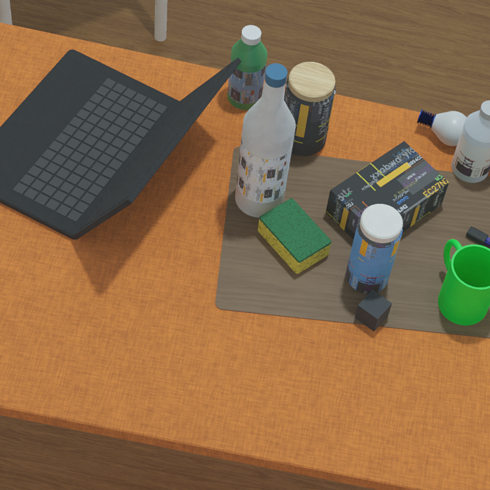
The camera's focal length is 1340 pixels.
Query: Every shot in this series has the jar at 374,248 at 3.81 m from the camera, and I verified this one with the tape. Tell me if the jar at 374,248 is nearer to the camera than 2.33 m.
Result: no
